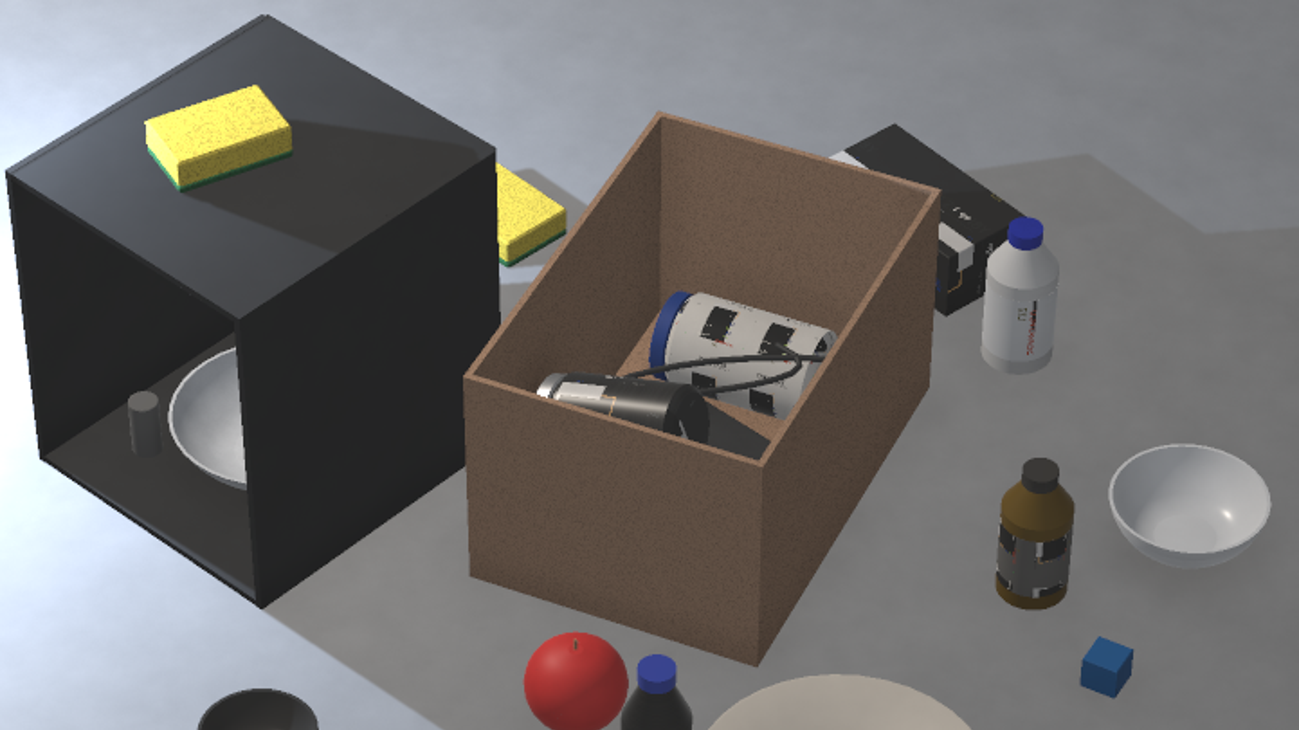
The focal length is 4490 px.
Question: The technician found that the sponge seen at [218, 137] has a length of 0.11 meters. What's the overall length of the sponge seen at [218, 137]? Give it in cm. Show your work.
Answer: Physical size ≈ 11.0 cm (as stated)
So the length is 11.0 cm.
